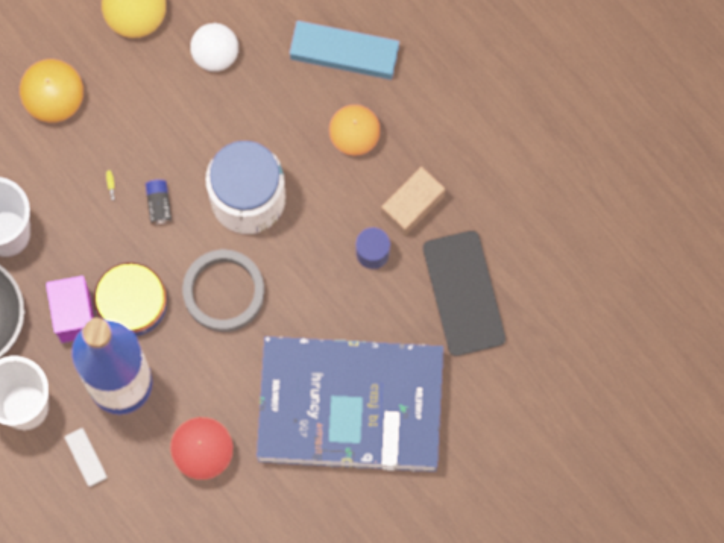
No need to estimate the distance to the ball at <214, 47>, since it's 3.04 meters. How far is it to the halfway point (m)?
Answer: It works out to 1.52 meters.
